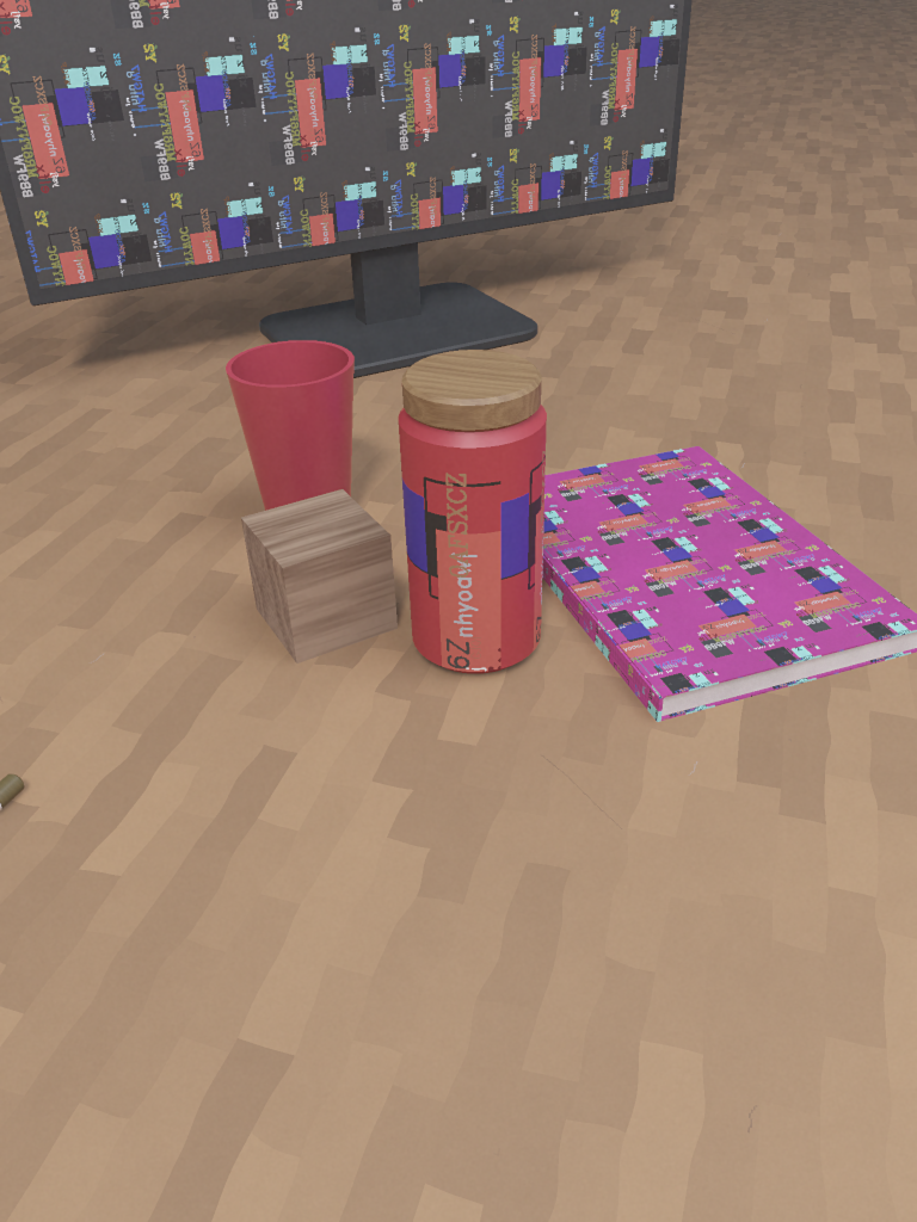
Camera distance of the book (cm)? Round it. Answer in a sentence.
It's about 53 centimetres away.

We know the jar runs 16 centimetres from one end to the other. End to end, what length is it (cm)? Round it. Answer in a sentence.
It's 16 centimetres long.

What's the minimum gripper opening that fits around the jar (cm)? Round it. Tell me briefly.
7 centimetres

